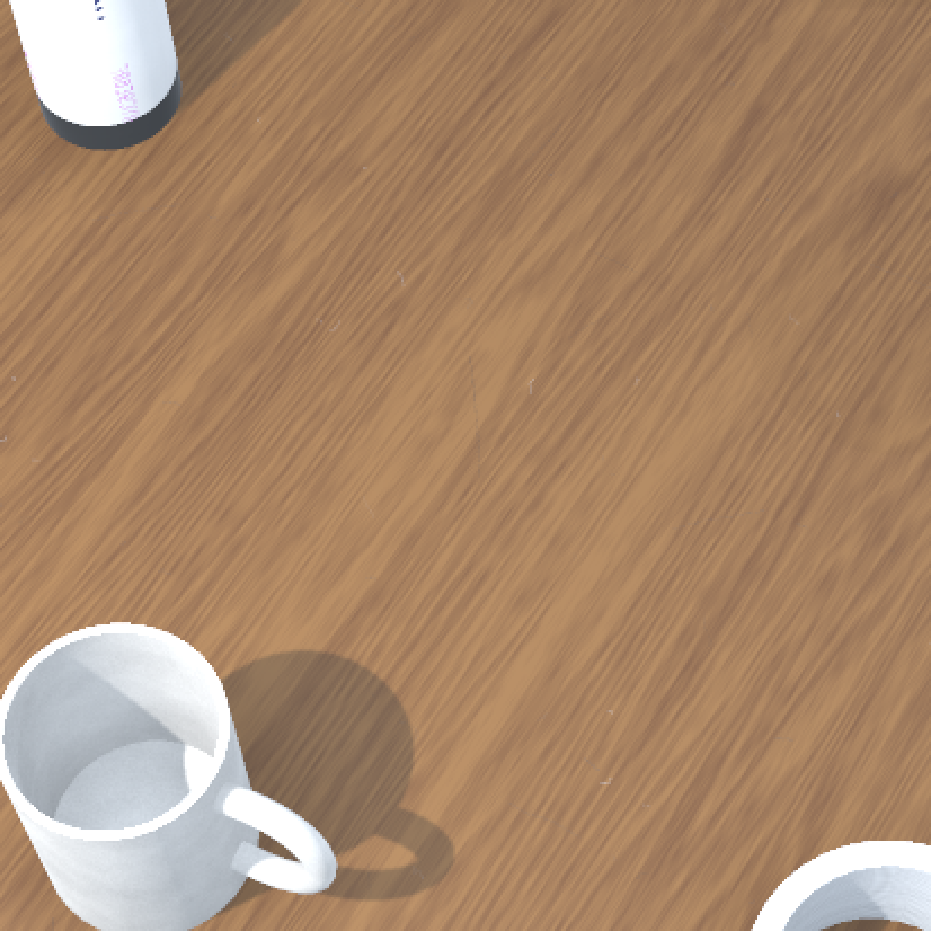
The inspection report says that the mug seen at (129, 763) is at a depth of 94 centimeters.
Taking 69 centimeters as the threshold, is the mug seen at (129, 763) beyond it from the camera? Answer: Yes.
